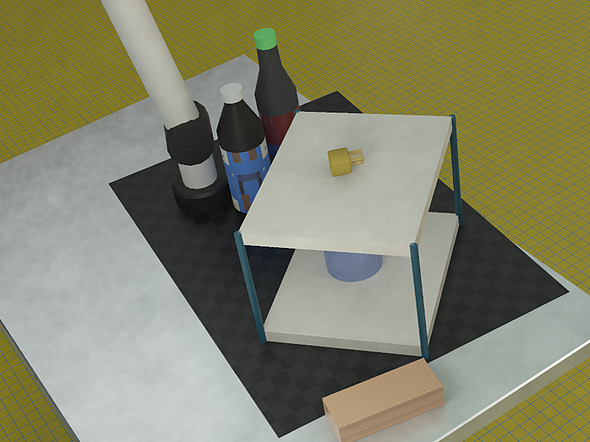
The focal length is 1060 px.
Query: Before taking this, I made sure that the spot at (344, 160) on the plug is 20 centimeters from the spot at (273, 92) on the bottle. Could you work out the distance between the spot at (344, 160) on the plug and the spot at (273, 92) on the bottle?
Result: 20 centimeters
